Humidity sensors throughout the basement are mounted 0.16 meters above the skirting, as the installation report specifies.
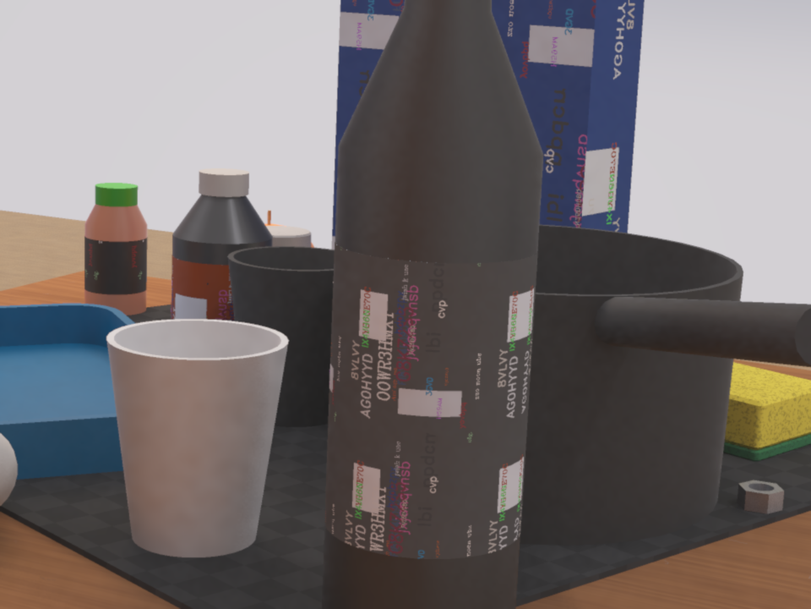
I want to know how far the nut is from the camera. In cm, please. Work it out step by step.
Real size: about 2.2 cm
Edges: (737, 494), (782, 499)
Size in the image = sqrt((782 - 737)^2 + (499 - 494)^2) = 45 px
Focal length: about 1650 px
Distance from the camera = focal length * real size / size in the image = 1650 * 2.2 / 45 = 80.7 cm
